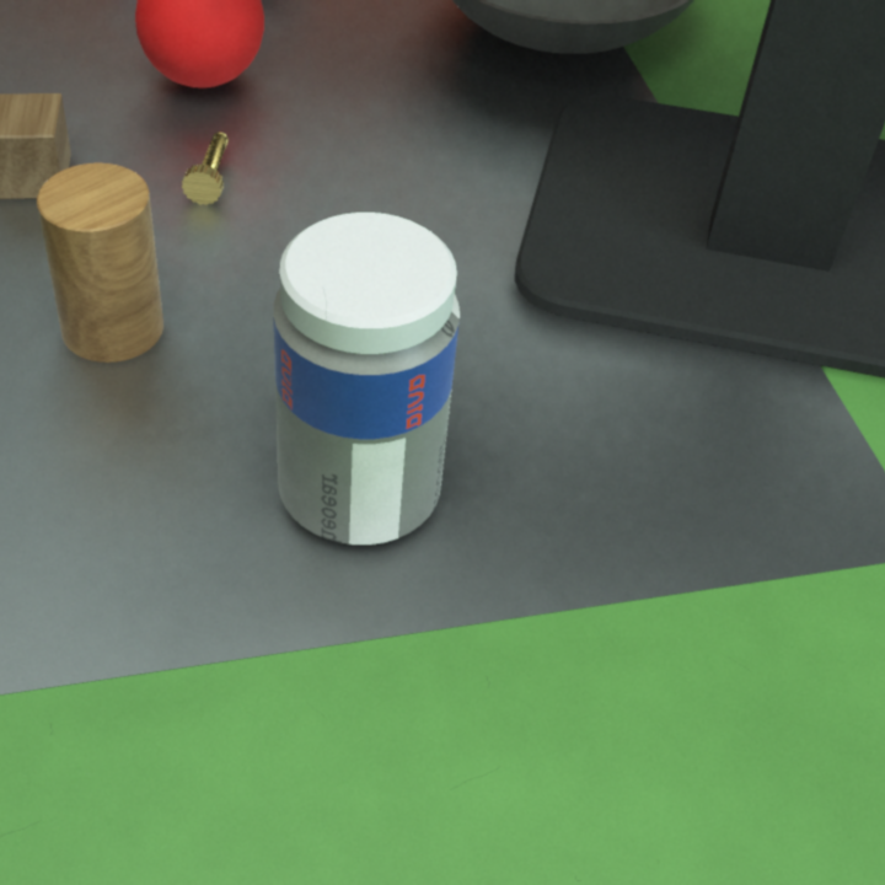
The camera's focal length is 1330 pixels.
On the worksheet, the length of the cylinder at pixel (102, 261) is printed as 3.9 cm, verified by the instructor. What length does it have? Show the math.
Real size ≈ 3.9 cm (your figure)
There's nothing to calculate: the length is 3.9 cm.
